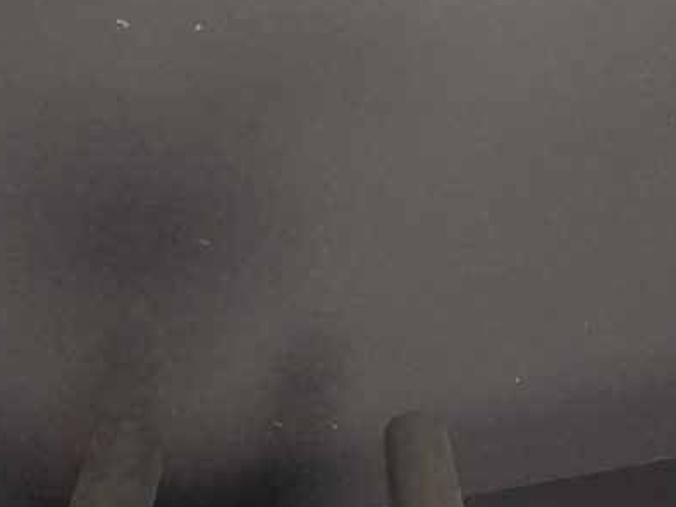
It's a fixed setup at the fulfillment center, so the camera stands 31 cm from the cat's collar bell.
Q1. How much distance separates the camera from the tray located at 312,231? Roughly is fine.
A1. 23 cm

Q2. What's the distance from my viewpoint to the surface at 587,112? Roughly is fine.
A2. 21 cm

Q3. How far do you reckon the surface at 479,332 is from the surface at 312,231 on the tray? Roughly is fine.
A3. 6 cm

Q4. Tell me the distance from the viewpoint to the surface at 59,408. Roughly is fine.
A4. 26 cm

